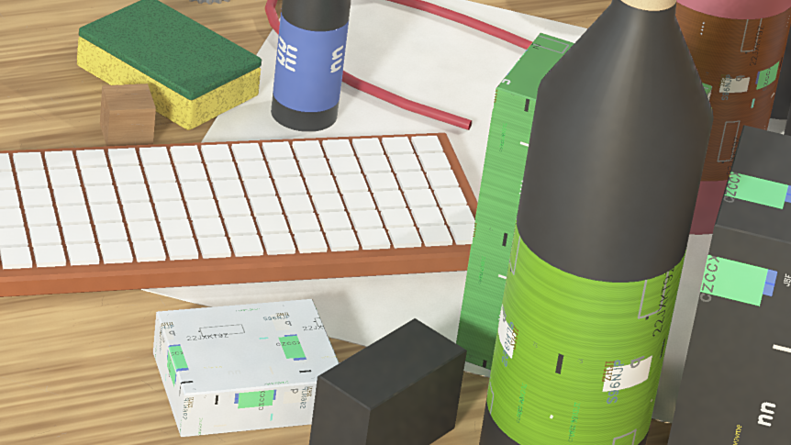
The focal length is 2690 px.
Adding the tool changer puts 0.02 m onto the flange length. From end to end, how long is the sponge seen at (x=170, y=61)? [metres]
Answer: 0.11 m
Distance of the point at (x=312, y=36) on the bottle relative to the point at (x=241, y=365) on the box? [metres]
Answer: 0.28 m
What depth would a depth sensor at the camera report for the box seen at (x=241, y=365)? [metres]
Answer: 1.44 m
